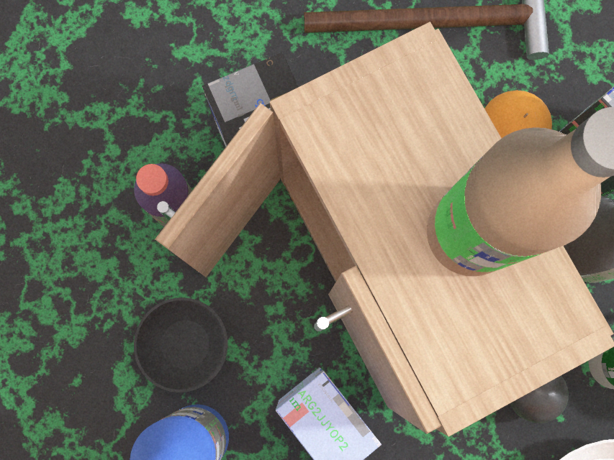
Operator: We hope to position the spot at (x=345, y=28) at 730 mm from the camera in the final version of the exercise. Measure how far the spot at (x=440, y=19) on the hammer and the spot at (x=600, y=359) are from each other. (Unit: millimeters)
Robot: 448
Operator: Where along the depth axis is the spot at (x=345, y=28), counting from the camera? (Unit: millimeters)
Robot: 962
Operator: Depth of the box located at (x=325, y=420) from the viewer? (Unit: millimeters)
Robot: 762
